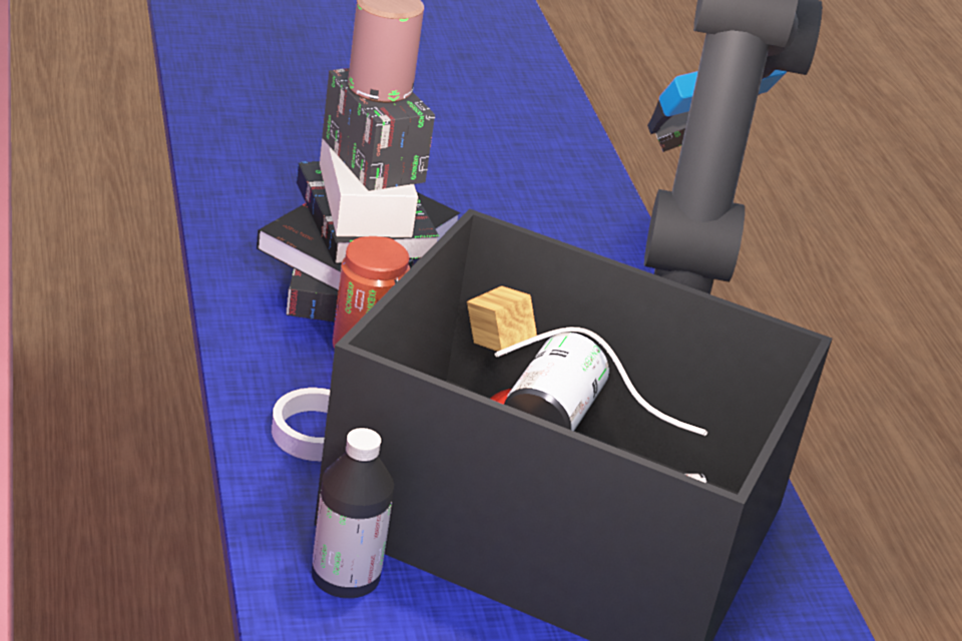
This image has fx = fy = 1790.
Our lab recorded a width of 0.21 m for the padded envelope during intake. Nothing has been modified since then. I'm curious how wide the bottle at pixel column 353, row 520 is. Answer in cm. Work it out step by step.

Distance from the camera ≈ 165.4 cm
Edge pixels: (319, 509), (389, 517)
Size in pixels = √((389 - 319)² + (517 - 509)²) = 70 px
Real size = distance from the camera × size in pixels / focal length = 165.4 × 70 / 1790 = 6.5 cm
